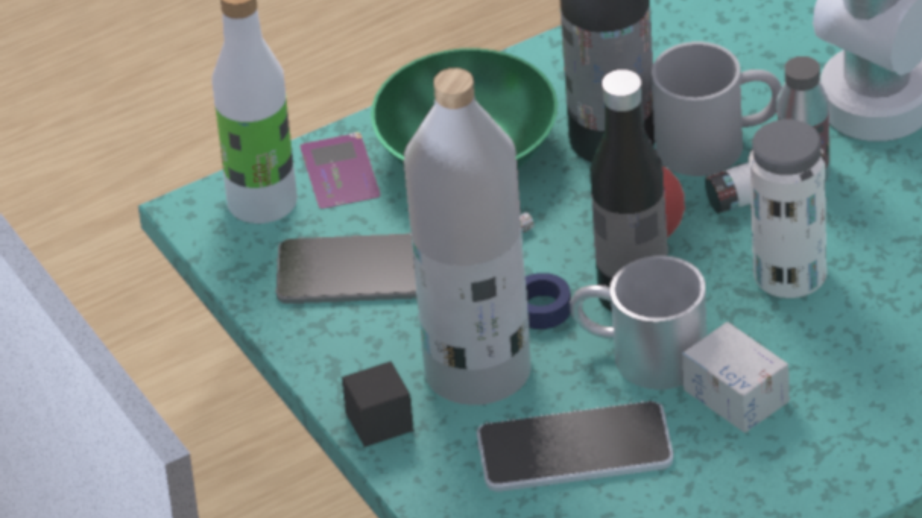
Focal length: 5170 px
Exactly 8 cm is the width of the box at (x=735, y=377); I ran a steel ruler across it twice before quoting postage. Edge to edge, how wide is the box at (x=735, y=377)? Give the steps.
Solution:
True span ≈ 8.0 cm (from the question)
There's nothing to calculate: the width is 8.0 cm.
